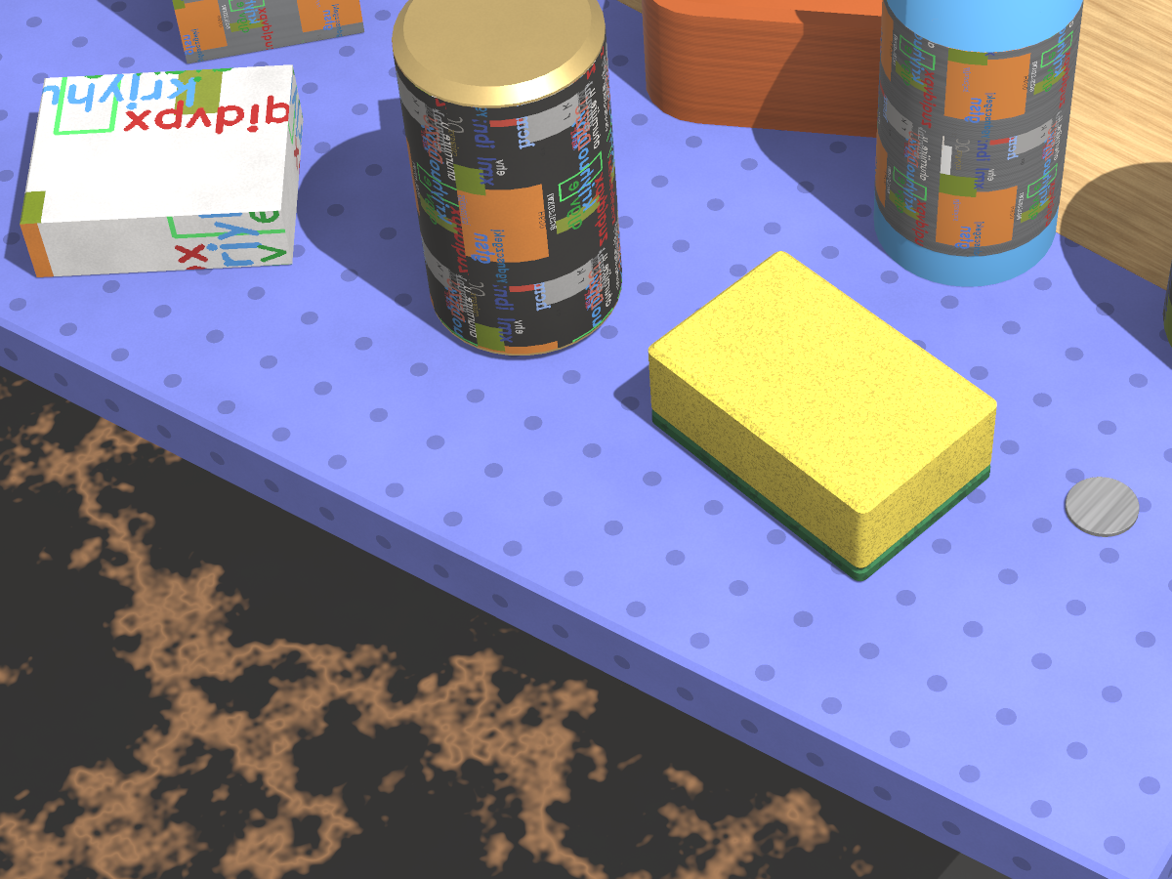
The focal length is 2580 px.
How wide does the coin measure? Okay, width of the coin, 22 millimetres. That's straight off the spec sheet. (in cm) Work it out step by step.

Physical size ≈ 2.2 cm, as given
So the width is 2.2 cm.
